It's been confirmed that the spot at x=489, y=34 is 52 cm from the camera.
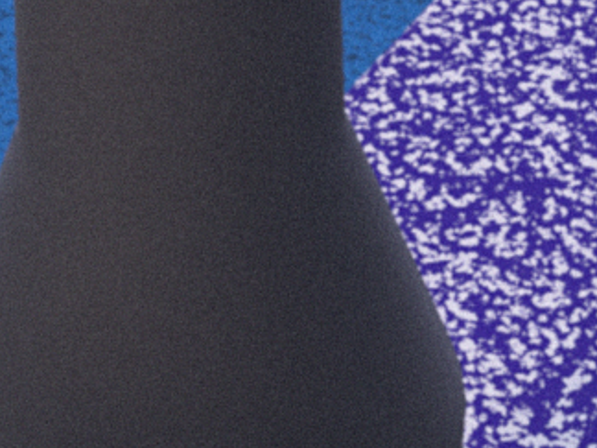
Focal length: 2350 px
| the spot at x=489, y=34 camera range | 52 cm |
